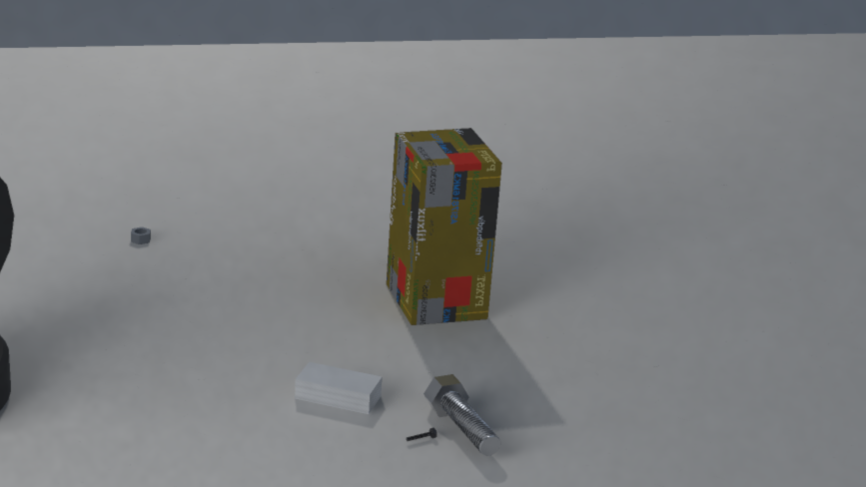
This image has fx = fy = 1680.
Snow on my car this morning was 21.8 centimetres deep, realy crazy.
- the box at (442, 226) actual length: 14.8 centimetres
